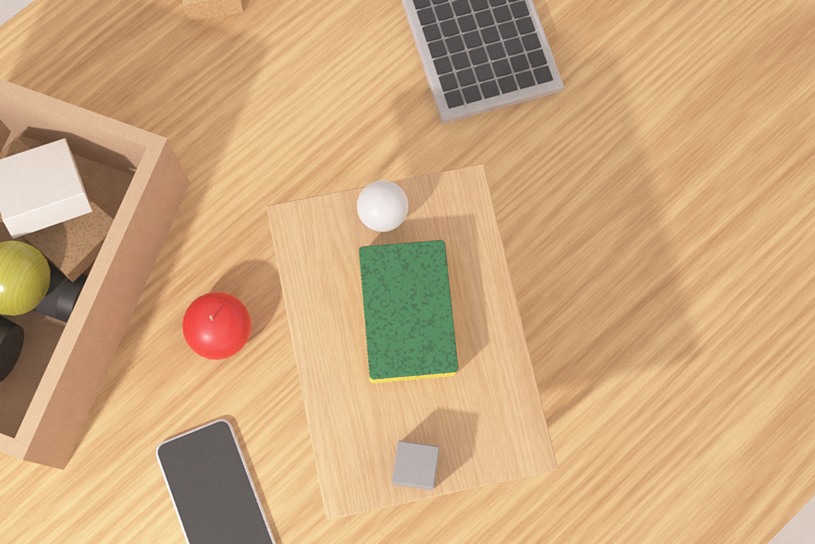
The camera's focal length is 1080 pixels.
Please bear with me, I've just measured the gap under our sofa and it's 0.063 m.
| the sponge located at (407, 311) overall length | 0.113 m. |
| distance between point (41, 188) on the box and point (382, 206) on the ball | 0.315 m. |
